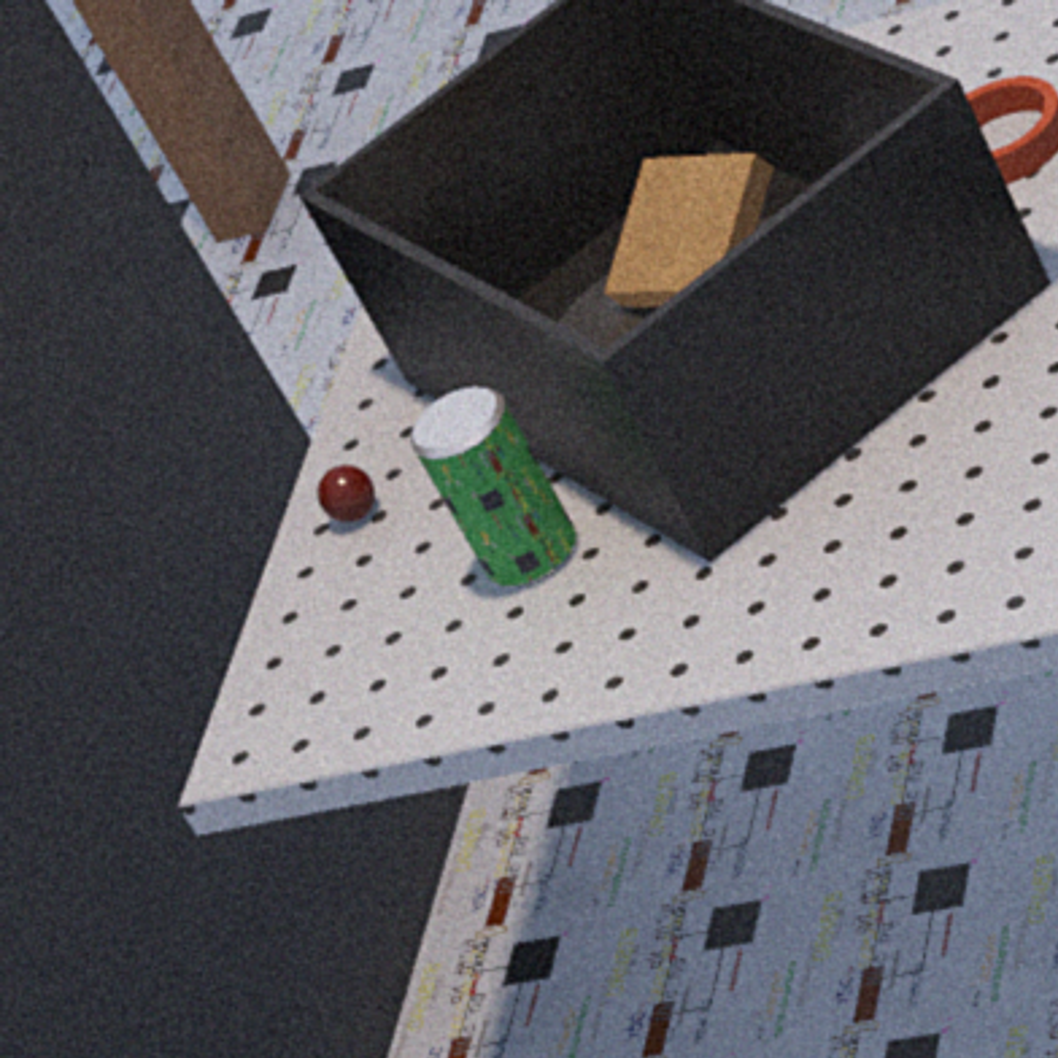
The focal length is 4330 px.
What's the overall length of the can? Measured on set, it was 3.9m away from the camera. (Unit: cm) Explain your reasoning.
Depth = 390.0 cm, as given
Edges: (443, 398), (544, 576)
Size in the image = sqrt((544 - 443)^2 + (576 - 398)^2) = 205 px
Real size = depth * size in the image / focal length = 390.0 * 205 / 4330 = 18.5 cm
